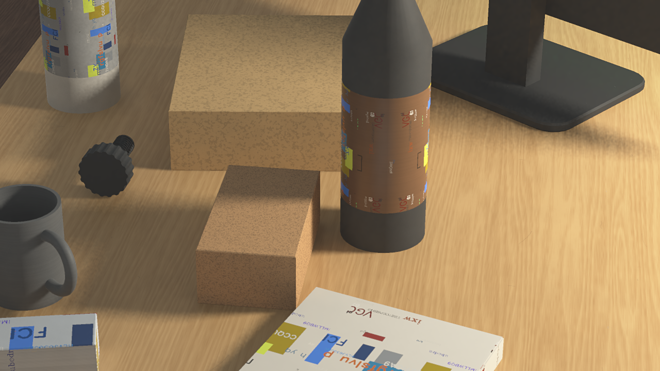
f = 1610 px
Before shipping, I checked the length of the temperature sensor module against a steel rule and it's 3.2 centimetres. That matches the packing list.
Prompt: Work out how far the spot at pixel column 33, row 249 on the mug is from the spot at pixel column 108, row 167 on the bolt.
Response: Approx. 19 centimetres

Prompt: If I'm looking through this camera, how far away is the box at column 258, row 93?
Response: Approx. 155 centimetres

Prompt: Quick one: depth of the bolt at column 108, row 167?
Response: Approx. 148 centimetres

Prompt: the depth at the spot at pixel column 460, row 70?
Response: Approx. 172 centimetres

